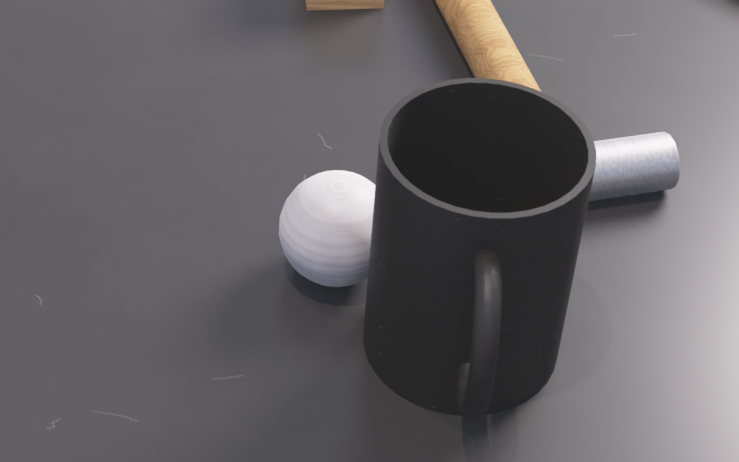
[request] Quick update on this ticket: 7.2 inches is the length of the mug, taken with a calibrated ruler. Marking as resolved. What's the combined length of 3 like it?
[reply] 21.6 inches
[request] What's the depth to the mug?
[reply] 32.4 inches
